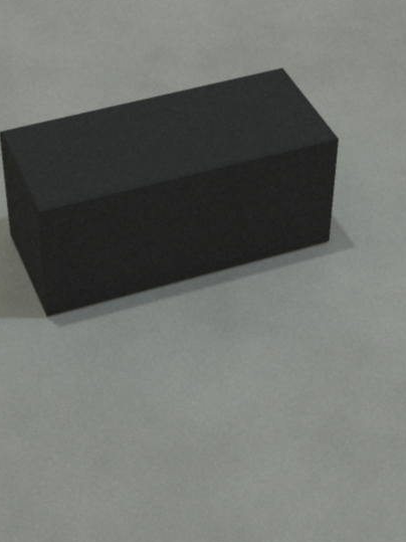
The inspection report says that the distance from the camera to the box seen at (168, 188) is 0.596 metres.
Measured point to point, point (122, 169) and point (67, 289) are 0.06 metres apart.
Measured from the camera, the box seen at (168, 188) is 0.596 metres away.
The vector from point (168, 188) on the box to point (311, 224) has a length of 0.084 metres.
